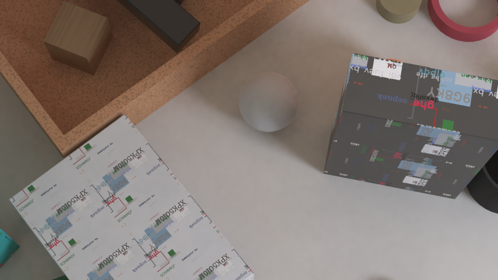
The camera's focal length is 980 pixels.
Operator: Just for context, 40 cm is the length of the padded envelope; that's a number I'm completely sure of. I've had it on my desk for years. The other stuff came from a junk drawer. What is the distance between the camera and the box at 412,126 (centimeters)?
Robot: approximately 90.2 cm
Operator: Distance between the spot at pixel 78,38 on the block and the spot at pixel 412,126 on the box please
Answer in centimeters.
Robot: approximately 40.4 cm
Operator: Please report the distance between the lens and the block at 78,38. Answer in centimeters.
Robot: approximately 109.5 cm
